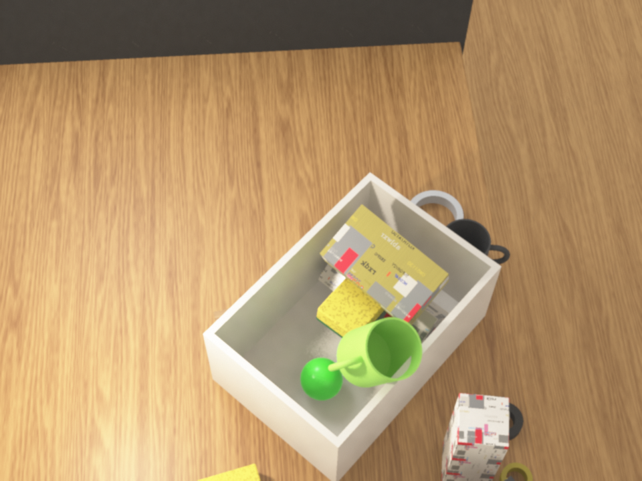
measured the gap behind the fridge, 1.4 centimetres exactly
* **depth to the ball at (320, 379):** 157 centimetres.
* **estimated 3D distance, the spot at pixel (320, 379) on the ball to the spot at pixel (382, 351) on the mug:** 11 centimetres.
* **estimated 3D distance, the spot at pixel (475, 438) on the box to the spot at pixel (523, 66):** 193 centimetres.
